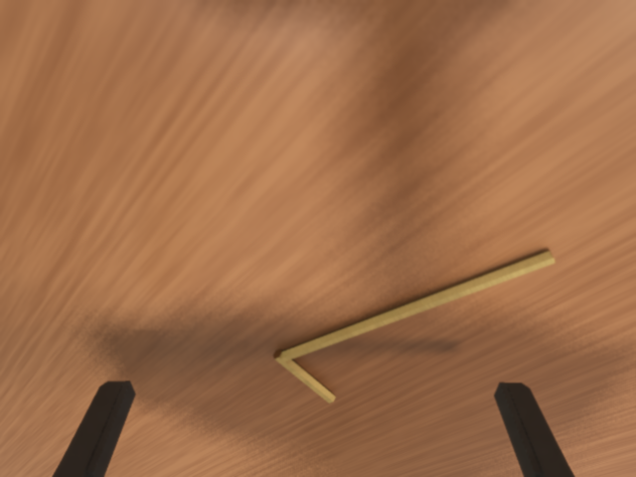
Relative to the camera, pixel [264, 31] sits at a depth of 2.5 inches.
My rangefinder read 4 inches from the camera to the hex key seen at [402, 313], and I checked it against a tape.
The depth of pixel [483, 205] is 3.3 inches.
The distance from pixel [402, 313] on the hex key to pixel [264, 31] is 2.7 inches.
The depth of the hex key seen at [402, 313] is 4 inches.
